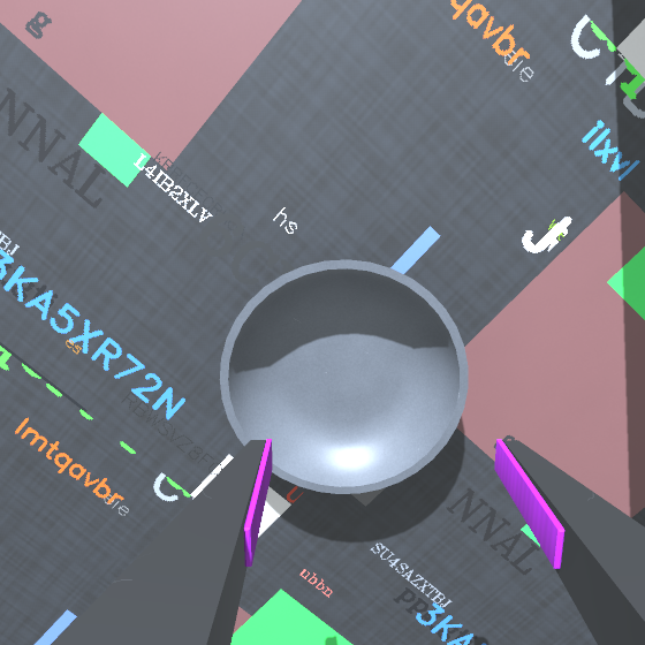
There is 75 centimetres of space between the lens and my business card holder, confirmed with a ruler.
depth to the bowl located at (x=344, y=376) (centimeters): 20
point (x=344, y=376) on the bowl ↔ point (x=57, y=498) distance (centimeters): 13
